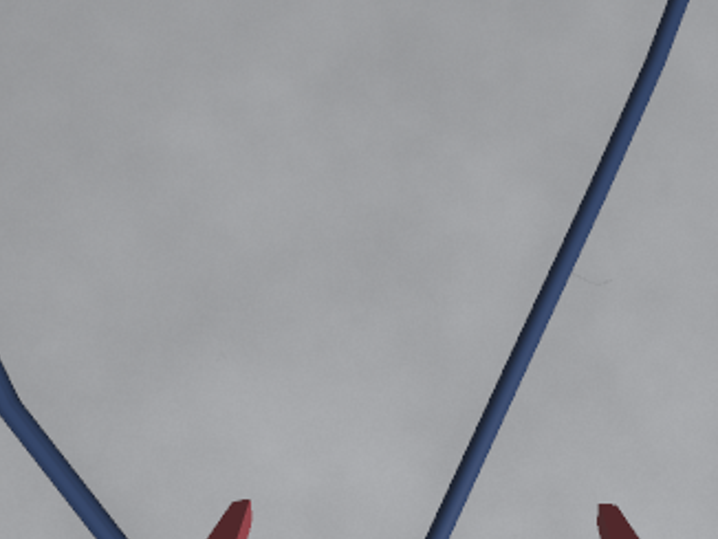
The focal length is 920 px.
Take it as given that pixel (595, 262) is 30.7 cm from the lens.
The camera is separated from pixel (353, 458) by 29.2 cm.
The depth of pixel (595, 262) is 30.7 cm.
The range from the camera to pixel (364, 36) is 31 cm.
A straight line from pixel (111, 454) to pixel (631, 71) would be 21.5 cm long.
